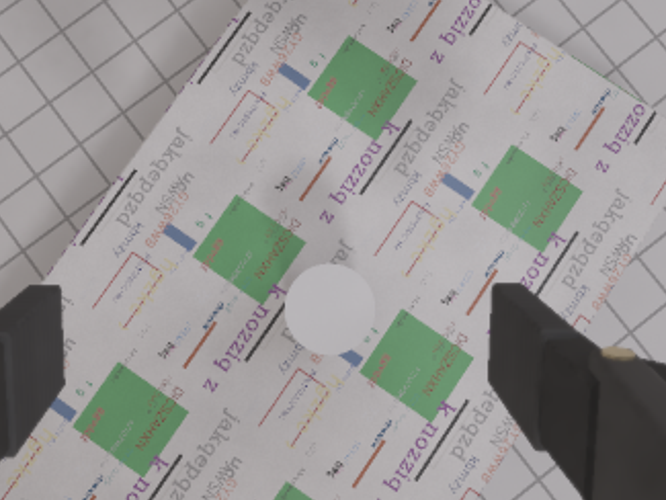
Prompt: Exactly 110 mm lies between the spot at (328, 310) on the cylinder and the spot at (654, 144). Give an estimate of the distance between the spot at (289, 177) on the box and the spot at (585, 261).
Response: 83 mm

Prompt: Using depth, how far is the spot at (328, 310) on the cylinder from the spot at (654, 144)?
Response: 110 mm

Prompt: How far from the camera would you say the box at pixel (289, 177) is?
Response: 217 mm

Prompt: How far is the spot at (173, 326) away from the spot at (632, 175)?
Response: 131 mm

